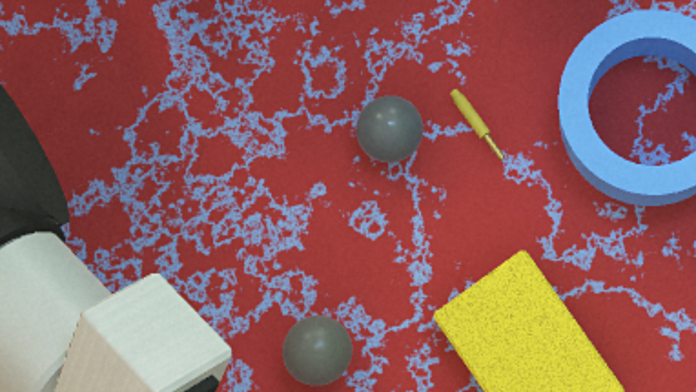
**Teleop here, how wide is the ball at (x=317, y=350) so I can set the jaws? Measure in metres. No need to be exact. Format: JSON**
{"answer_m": 0.04}

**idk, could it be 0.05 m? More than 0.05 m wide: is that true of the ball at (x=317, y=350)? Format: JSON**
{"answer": false}

